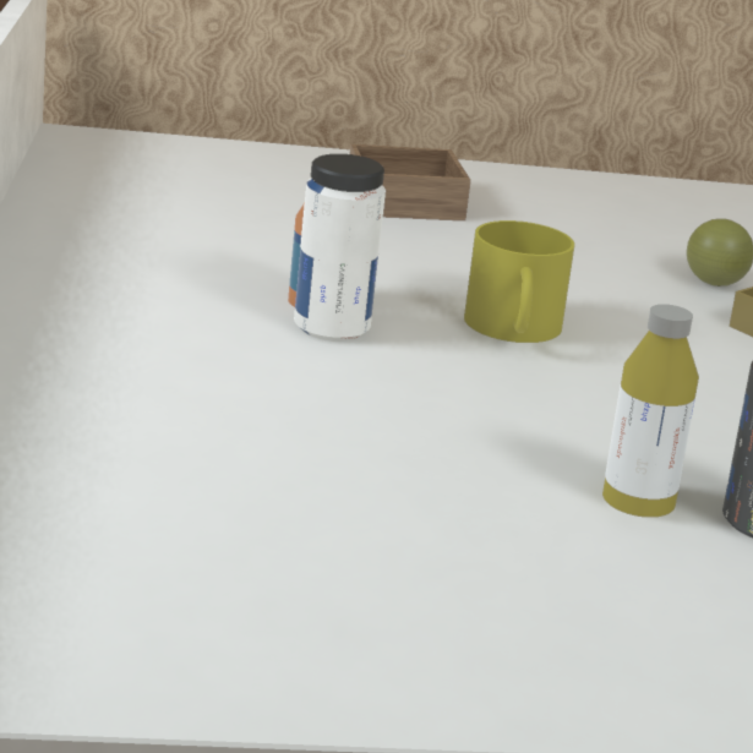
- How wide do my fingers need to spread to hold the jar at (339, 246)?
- For the jar at (339, 246), the width is 6.4 cm.
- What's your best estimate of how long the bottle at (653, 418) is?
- The longest visible dimension of the bottle at (653, 418) is 15.3 cm.
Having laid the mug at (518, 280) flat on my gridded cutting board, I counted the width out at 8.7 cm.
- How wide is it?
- For the mug at (518, 280), the width is 8.7 cm.
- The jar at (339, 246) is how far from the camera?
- The jar at (339, 246) sits 138.8 cm from the camera.
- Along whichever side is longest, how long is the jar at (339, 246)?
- The longest visible dimension of the jar at (339, 246) is 15.7 cm.
